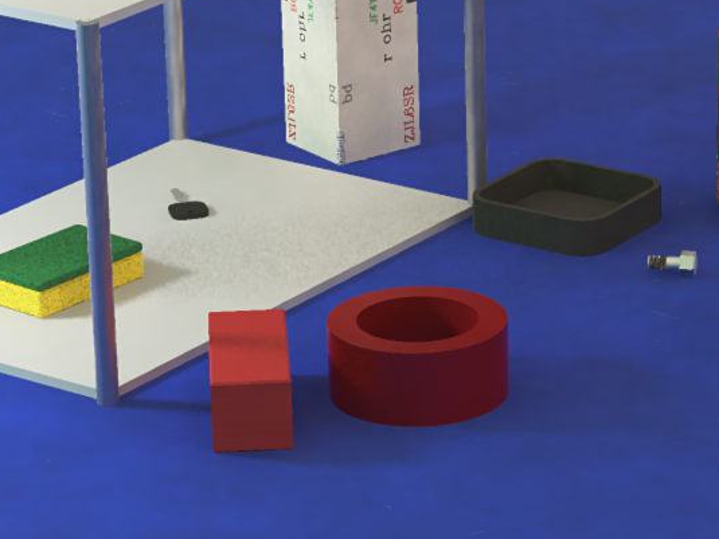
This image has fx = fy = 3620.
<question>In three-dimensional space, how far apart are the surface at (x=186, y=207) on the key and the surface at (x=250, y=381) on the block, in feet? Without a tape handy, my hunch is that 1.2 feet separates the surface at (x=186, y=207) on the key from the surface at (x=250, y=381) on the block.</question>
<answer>1.3 feet</answer>
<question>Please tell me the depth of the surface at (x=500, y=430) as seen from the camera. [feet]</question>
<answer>7.2 feet</answer>
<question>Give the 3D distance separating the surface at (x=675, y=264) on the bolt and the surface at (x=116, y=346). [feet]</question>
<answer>1.3 feet</answer>
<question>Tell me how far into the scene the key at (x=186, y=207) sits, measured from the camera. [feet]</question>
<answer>8.3 feet</answer>
